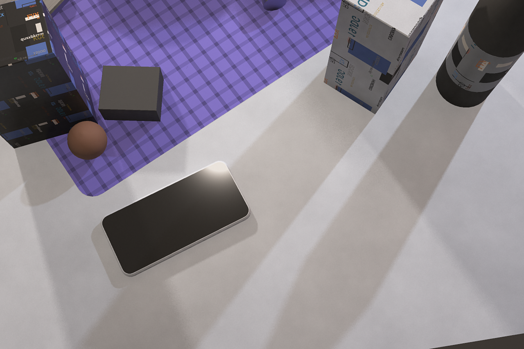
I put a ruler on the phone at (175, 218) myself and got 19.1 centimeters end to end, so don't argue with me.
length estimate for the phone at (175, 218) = 19.1 centimeters
